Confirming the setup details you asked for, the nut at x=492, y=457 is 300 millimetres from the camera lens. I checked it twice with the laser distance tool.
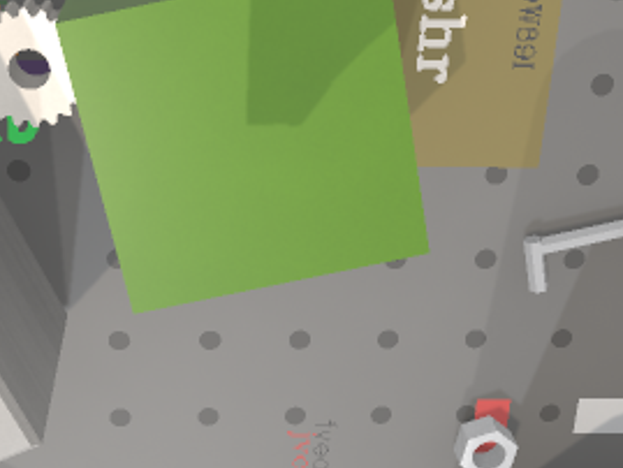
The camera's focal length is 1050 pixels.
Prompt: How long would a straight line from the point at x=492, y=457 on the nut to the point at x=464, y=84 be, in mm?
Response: 109

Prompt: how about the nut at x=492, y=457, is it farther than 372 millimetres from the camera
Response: no

